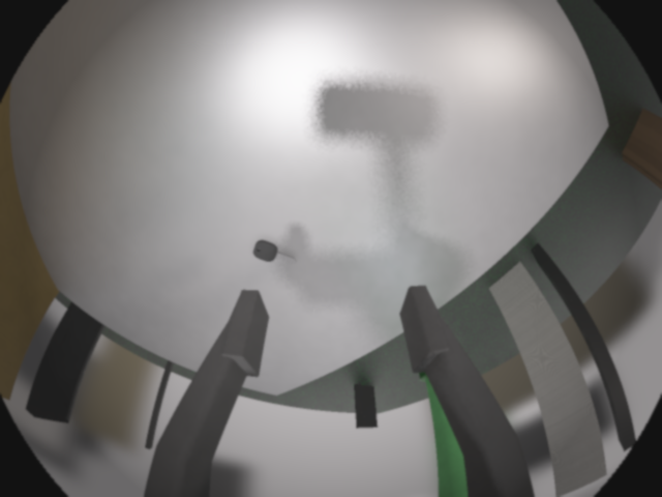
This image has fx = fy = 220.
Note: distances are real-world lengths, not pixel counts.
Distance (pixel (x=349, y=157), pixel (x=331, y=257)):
0.092 m
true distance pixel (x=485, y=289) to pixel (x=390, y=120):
1.694 m
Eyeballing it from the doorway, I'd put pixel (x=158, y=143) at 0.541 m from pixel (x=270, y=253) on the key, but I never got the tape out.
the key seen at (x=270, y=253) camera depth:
0.196 m
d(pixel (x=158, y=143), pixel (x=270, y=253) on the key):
0.139 m
